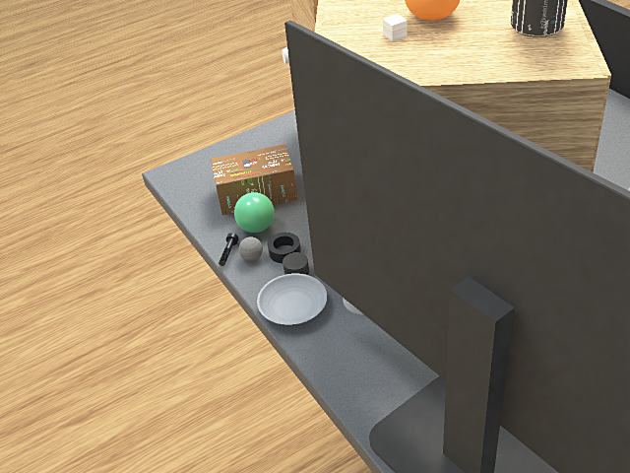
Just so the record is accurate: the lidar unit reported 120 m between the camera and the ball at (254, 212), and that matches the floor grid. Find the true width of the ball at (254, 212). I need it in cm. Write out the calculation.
120 m can't be right, so I'll go by the picture.
Depth ~ 120.2 cm
Edges: (240, 226), (268, 198)
Span in pixels = sqrt((268 - 240)**2 + (226 - 198)**2) = 40 px
Focal length ~ 780 px
Real span = depth * span in pixels / focal length = 120.2 * 40 / 780 = 6.2 cm
